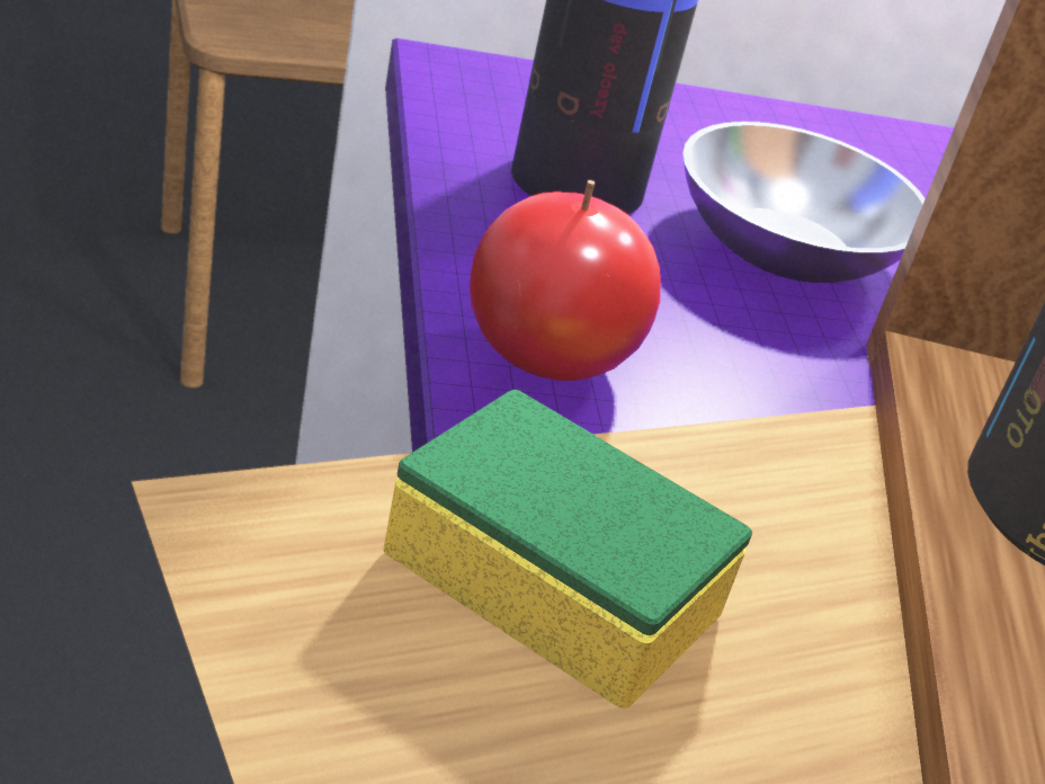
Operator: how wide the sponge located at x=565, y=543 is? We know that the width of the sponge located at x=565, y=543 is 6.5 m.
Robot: Roughly 6.5 cm. The 6.5 m figure must have the wrong number or unit.
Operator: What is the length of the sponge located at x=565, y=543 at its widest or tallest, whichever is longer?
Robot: Around 9.7 cm, longest side.
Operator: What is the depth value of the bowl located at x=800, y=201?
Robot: Roughly 66.9 cm from the viewpoint.
